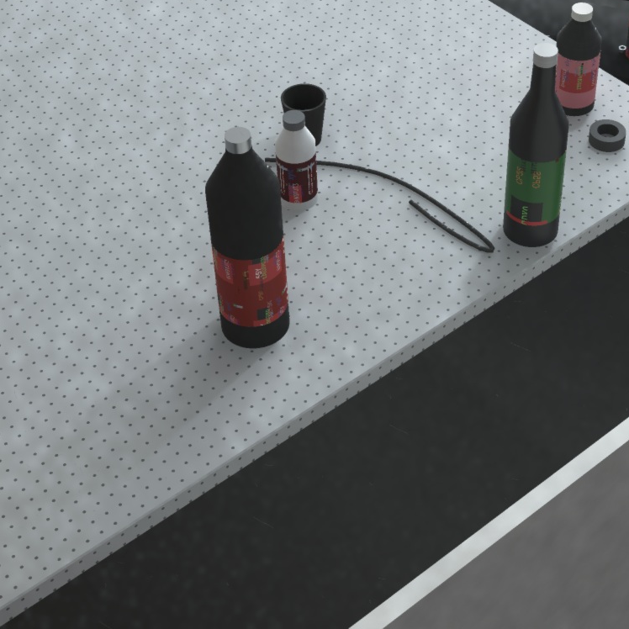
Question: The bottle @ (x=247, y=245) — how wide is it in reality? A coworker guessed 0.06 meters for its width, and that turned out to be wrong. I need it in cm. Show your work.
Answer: Depth ≈ 169.6 cm
Endpoints: (211, 240), (283, 234)
Span in the image = √((283 − 211)² + (240 − 234)²) = 72 px
Focal length ≈ 1420 px
Physical span = depth × span in the image / focal length = 169.6 × 72 / 1420 = 8.6 cm
